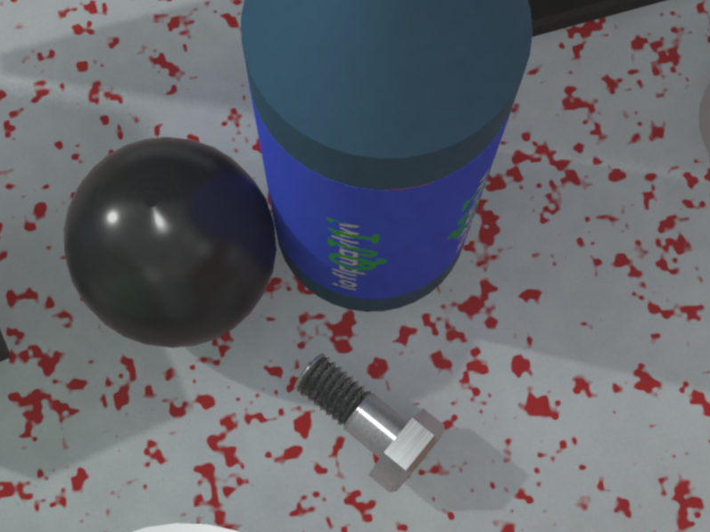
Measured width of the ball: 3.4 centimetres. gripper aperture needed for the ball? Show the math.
Actual size ≈ 3.4 cm (from the question)
Answer: 3.4 cm
